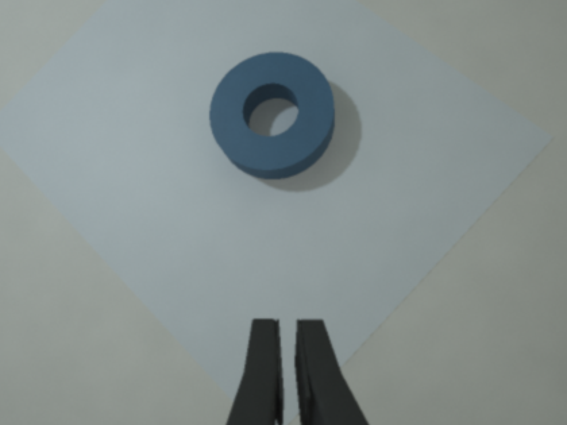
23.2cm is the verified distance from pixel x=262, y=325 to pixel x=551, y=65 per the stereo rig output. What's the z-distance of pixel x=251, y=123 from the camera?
The camera is 28.1cm from pixel x=251, y=123.

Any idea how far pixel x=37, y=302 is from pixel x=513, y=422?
27.3cm

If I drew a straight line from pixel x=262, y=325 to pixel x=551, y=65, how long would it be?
Straight line: 23.2cm.

